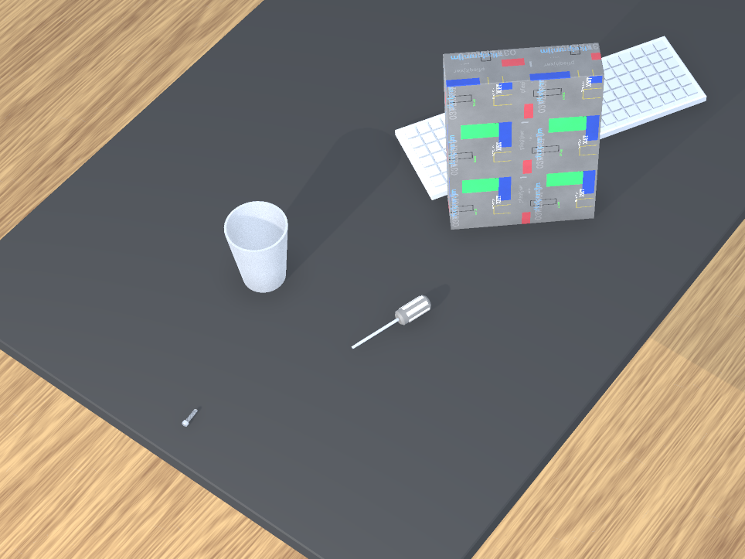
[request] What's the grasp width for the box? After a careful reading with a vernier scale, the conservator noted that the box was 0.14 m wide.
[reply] 0.14 m.
